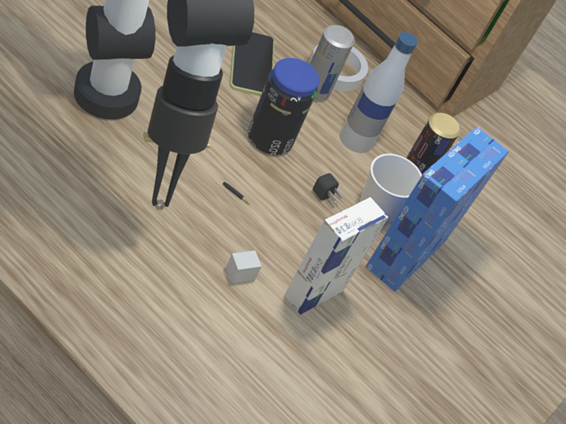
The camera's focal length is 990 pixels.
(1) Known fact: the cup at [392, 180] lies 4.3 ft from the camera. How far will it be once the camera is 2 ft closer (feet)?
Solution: 2.3 ft
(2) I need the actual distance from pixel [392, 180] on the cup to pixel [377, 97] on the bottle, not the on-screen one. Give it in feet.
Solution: 0.4 ft
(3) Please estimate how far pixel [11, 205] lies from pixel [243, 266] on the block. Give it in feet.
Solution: 0.9 ft
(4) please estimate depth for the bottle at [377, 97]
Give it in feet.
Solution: 4.3 ft
